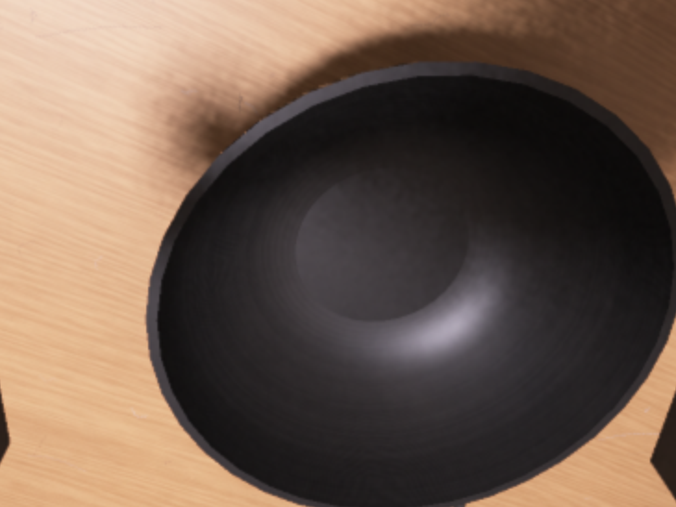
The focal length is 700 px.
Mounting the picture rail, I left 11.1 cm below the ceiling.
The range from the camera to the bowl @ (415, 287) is 24 cm.
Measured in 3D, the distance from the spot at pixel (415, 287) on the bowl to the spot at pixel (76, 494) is 16.1 cm.
